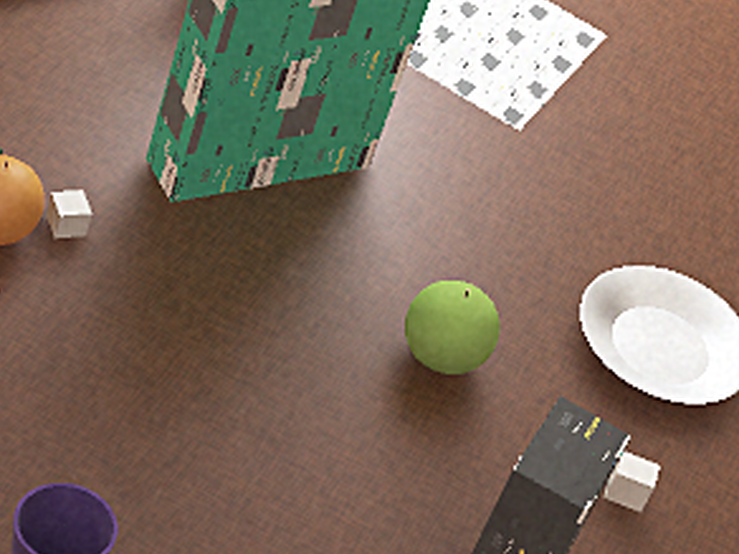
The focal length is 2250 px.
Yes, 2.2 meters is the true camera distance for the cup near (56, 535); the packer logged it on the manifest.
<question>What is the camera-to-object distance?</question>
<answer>That's 2.2 meters.</answer>
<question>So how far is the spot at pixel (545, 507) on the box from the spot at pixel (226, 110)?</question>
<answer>I get 0.64 meters.</answer>
